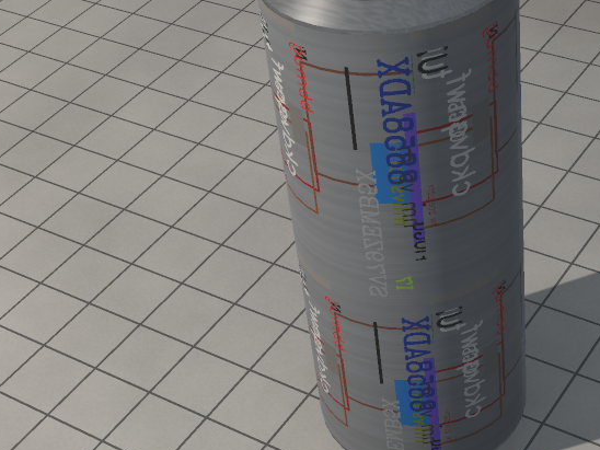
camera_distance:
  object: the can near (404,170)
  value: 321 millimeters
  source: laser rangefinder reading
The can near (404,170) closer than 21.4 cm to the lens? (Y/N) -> N
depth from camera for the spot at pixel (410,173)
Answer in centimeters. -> 32.2 cm
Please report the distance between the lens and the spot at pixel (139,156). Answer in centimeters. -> 54.2 cm
